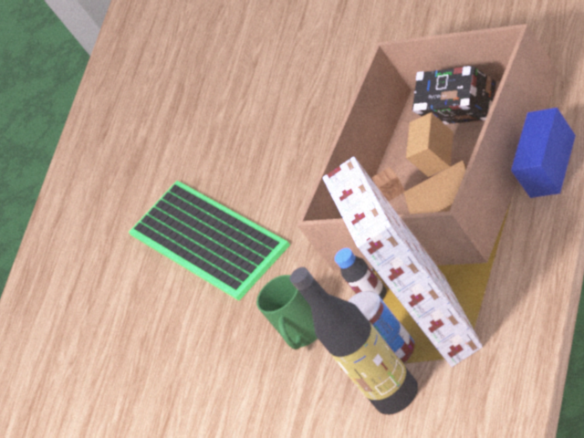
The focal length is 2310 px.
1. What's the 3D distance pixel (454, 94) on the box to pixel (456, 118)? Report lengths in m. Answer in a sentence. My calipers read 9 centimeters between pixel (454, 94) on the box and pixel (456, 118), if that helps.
Taking depth into account, pixel (454, 94) on the box and pixel (456, 118) are 0.09 m apart.
